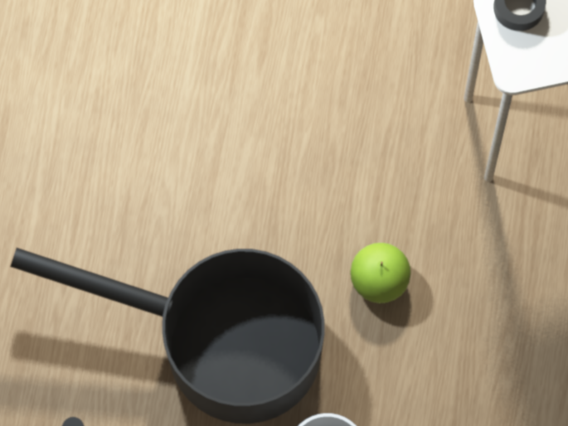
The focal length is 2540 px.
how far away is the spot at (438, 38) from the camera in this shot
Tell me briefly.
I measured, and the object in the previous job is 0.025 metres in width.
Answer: The spot at (438, 38) sits 2.84 metres from the camera.
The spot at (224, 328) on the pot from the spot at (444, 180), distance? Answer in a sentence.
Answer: As the crow flies, the spot at (224, 328) on the pot to the spot at (444, 180) is 0.29 metres.
